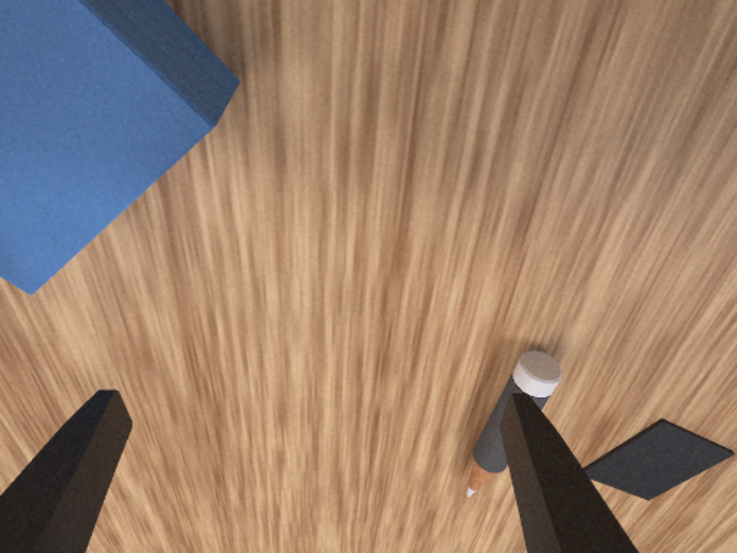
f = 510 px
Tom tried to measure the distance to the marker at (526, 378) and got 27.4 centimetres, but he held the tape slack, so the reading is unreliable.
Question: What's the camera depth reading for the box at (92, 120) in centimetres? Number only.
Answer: 12.7

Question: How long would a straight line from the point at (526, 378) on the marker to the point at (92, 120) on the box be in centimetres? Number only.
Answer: 18.4

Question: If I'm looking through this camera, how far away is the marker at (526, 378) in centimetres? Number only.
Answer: 22.1

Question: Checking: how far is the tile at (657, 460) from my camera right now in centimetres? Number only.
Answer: 28.5

